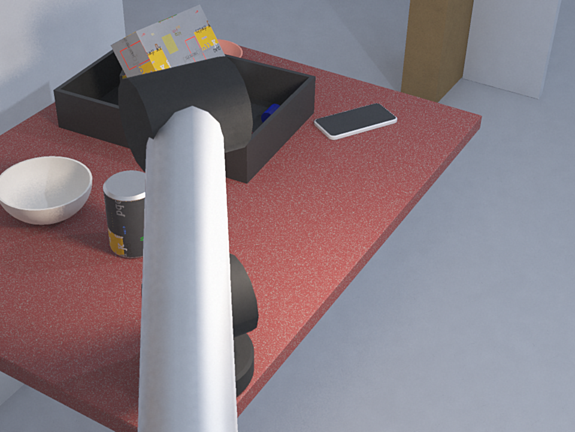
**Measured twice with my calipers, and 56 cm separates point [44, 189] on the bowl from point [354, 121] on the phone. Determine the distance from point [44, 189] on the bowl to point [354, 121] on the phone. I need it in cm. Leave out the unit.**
56

